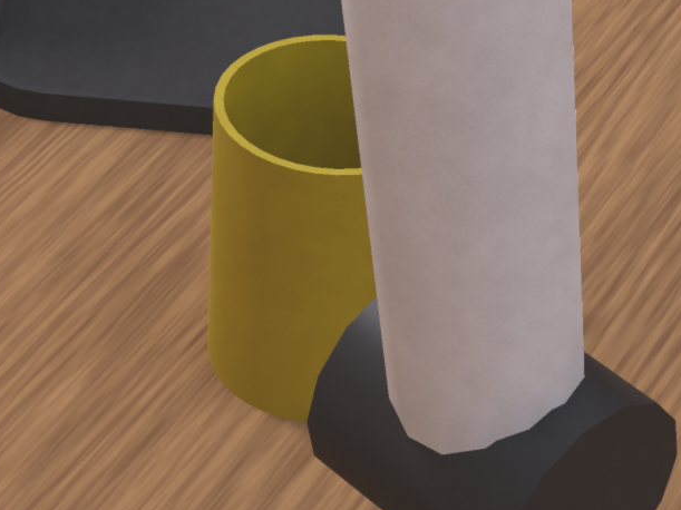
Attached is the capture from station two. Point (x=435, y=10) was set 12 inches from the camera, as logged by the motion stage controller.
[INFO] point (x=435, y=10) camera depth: 12 inches
